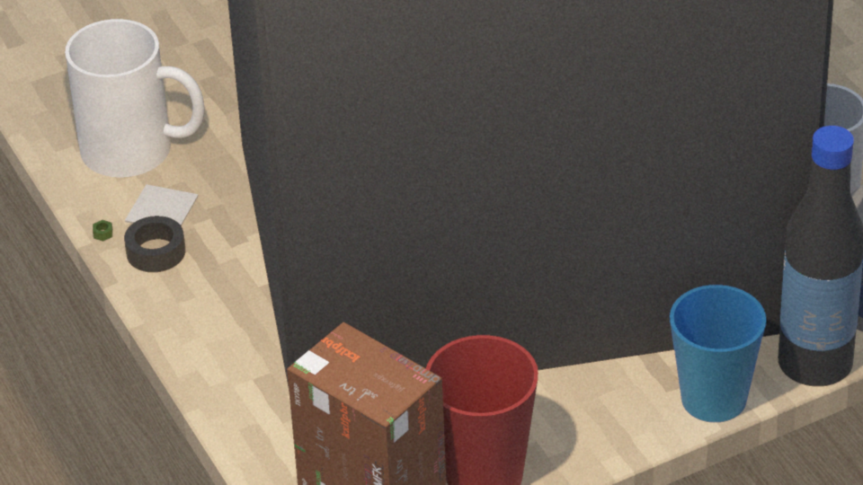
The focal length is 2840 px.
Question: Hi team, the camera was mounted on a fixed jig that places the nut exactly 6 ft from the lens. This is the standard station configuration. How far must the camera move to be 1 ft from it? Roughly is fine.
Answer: 5 ft.

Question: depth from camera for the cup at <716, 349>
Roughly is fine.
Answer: About 5 ft.

